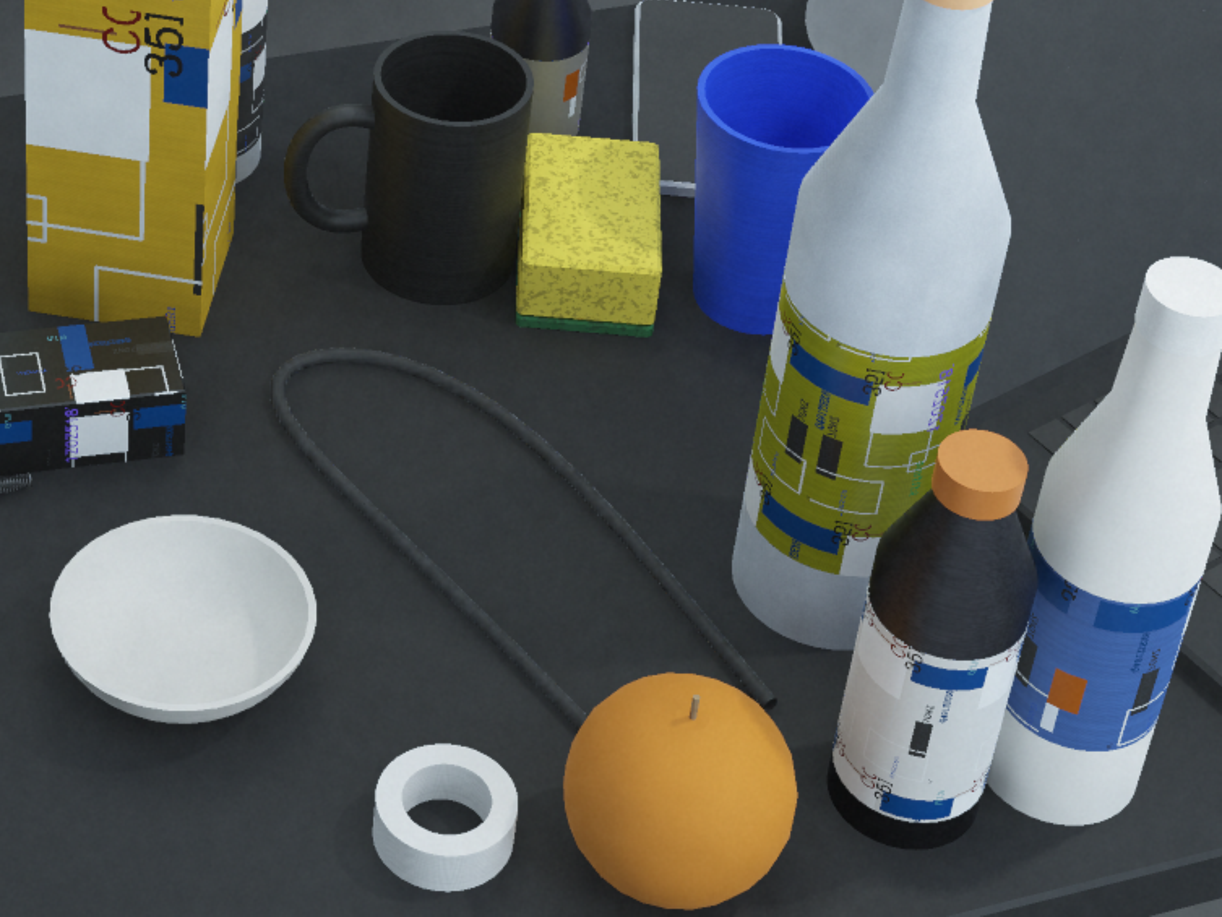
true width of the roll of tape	4.9 cm.
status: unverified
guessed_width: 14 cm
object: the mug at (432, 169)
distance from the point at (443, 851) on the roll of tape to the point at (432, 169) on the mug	31.6 cm.
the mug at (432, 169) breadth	10 cm.
